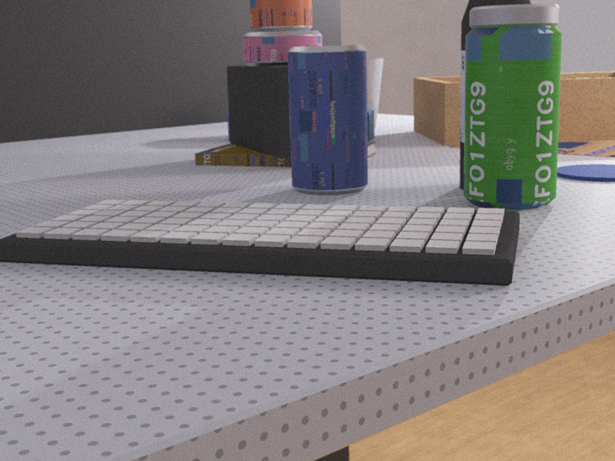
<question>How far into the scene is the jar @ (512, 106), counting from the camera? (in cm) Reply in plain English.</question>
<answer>It's 59.3cm away.</answer>
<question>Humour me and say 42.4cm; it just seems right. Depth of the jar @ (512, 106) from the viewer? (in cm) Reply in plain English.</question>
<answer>It's roughly 59.3cm from the lens.</answer>
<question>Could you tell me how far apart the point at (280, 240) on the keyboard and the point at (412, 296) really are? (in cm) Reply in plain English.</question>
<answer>It comes to 8.9cm.</answer>
